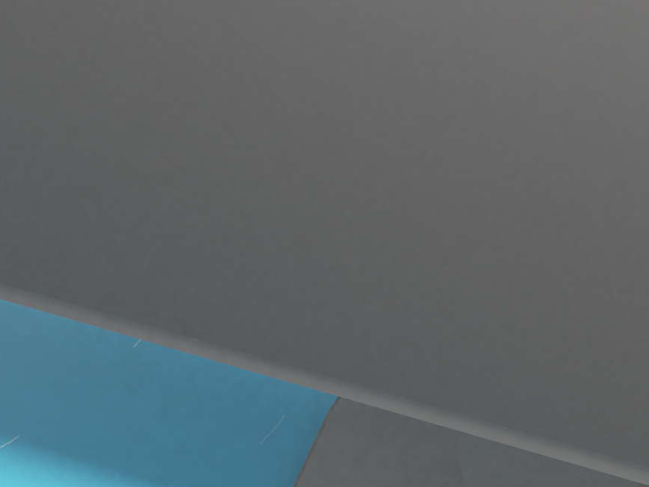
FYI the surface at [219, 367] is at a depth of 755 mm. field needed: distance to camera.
755 mm
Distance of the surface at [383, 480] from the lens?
715 mm
